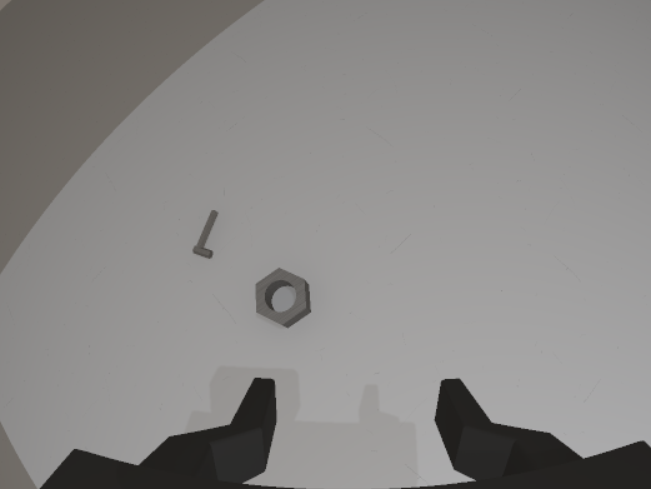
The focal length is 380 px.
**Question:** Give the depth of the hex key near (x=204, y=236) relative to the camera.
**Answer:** 26.9 cm

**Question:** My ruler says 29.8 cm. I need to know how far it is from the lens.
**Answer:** 29.8 cm

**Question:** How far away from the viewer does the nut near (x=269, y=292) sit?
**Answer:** 27 cm

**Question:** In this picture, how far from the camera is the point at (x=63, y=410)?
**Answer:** 27 cm

